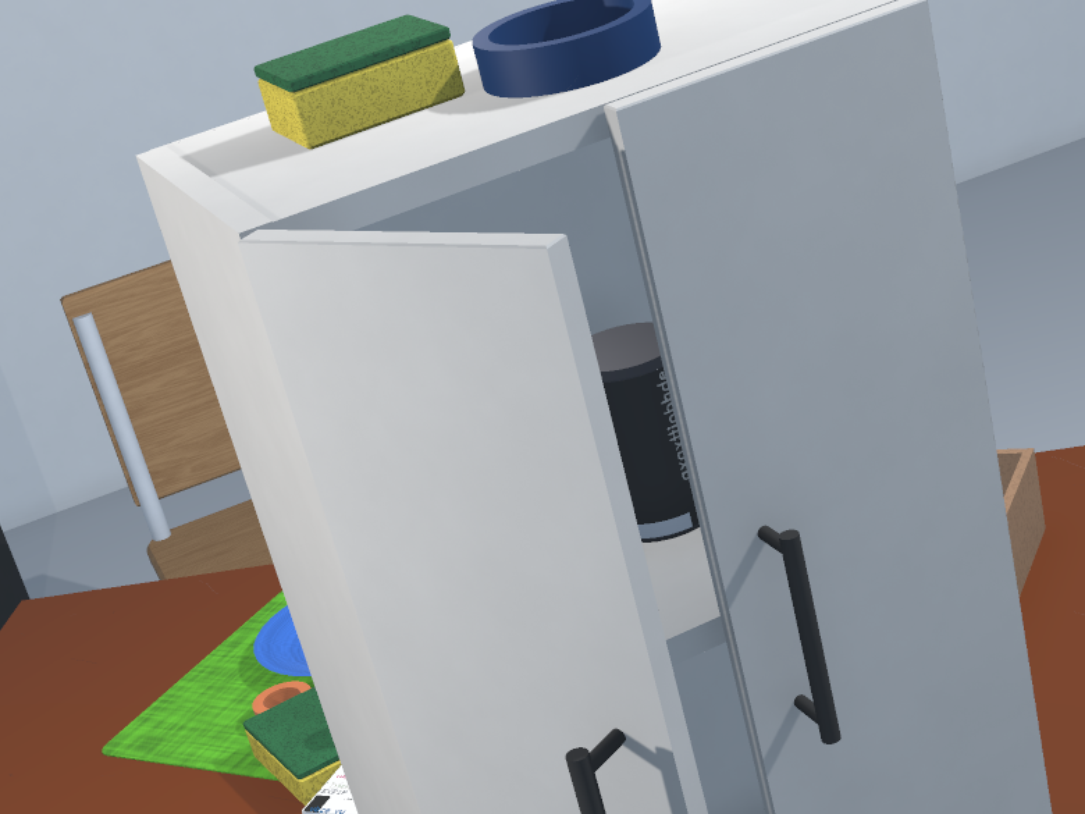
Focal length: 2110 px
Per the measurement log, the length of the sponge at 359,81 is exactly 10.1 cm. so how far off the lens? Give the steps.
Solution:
True span ≈ 10.1 cm (from the question)
Opposite edges: (268, 112), (453, 49)
Span in pixels = √((453 − 268)² + (112 − 49)²) = 195 px
Distance from the camera = focal length × true span / span in pixels = 2110 × 10.1 / 195 = 109.3 cm
